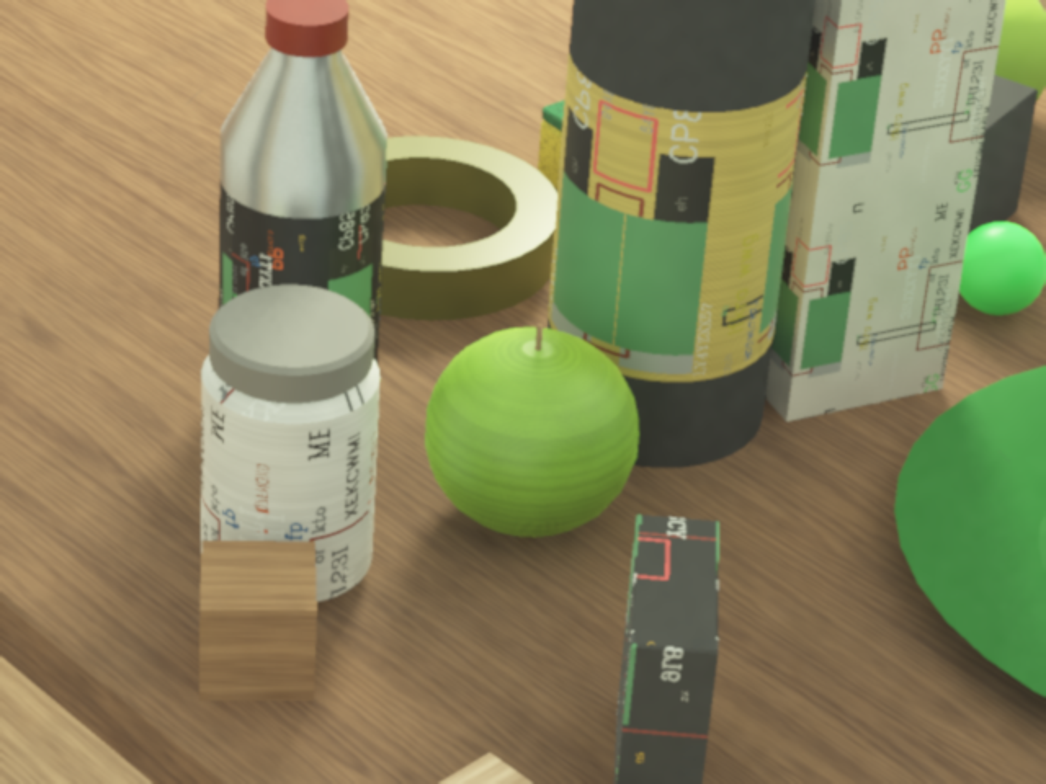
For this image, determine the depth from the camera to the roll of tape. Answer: approx. 125.5 cm
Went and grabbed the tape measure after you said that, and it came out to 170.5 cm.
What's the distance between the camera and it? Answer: 170.5 cm
